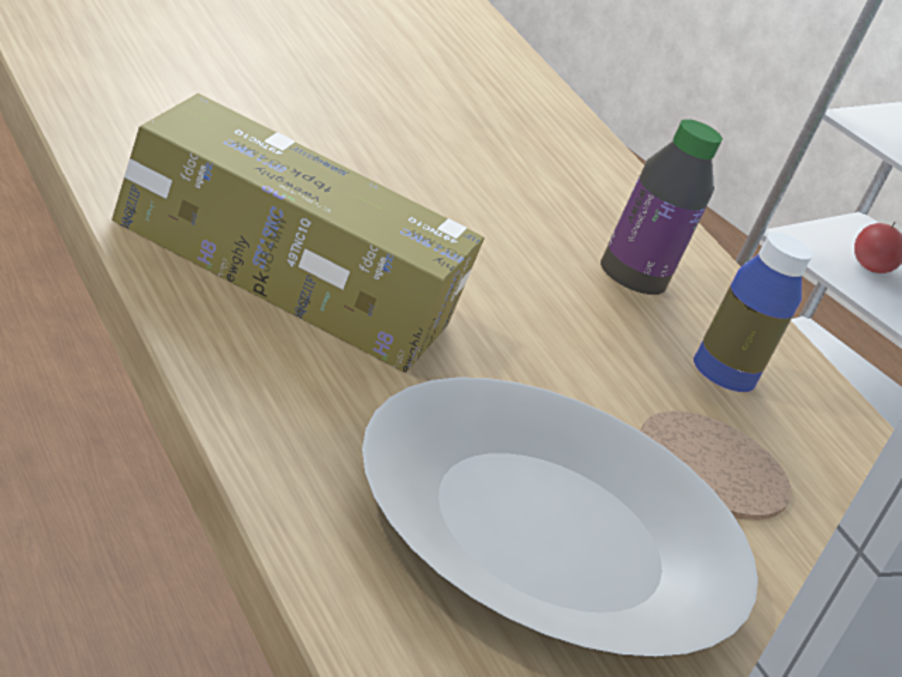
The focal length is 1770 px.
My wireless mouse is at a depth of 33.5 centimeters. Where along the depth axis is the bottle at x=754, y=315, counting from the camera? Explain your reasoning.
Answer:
Real size ≈ 4.3 cm
Opposite edges: (724, 296), (786, 326)
Size in the image = √((786 − 724)² + (326 − 296)²) = 69 px
Depth = focal length × real size ÷ size in the image = 1770 × 4.3 ÷ 69 = 110.3 cm
